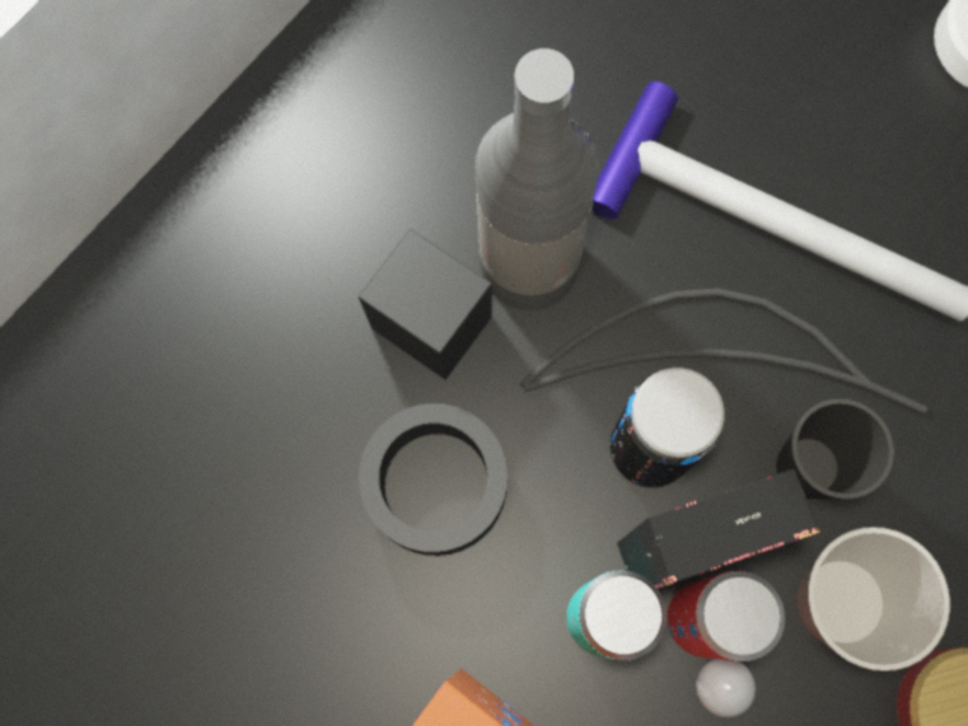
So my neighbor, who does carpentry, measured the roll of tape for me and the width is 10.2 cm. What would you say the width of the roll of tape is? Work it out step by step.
Physical size ≈ 10.2 cm (your figure)
There's nothing to calculate: the width is 10.2 cm.
